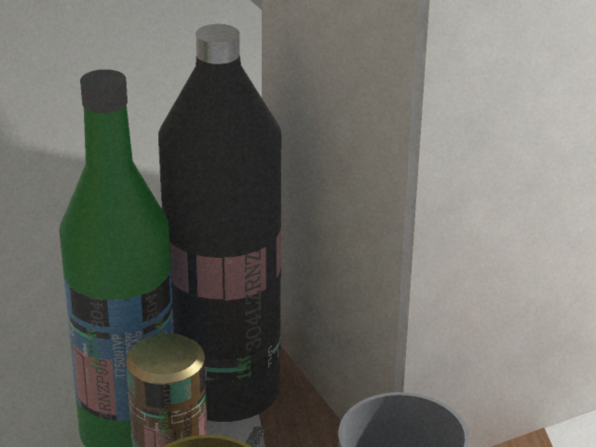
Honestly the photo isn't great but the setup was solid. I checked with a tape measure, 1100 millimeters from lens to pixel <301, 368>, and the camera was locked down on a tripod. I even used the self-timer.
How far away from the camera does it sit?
1100 millimeters

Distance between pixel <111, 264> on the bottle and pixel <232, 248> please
roughly 90 millimeters

